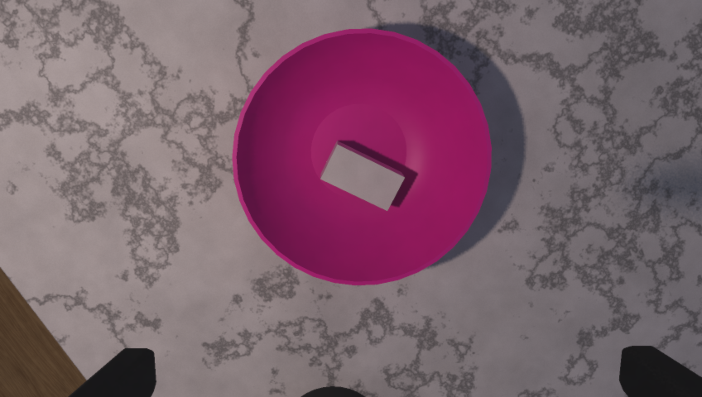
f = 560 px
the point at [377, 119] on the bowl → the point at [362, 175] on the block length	1.9 inches.
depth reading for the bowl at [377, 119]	17.4 inches.
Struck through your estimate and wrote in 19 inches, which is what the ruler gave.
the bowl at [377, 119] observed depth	19 inches.
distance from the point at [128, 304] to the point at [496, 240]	13.4 inches.
